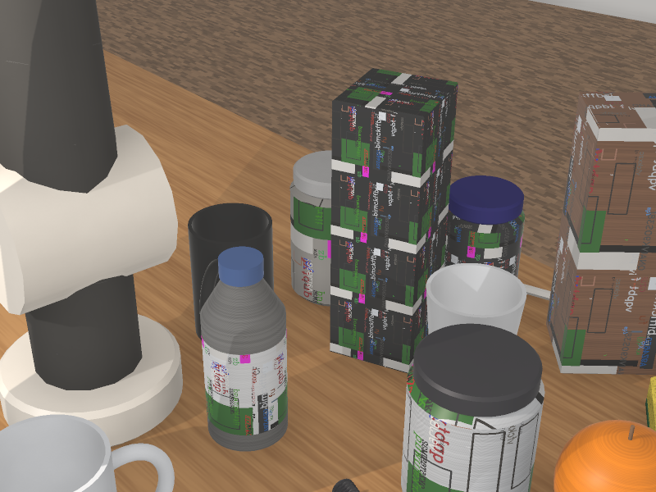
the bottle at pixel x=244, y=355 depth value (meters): 0.658
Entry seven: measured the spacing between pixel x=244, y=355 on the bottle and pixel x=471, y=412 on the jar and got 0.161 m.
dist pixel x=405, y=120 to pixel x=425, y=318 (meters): 0.183
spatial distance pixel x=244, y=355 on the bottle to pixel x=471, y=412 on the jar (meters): 0.161
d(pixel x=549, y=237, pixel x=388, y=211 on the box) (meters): 1.791
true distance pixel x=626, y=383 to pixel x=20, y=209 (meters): 0.471
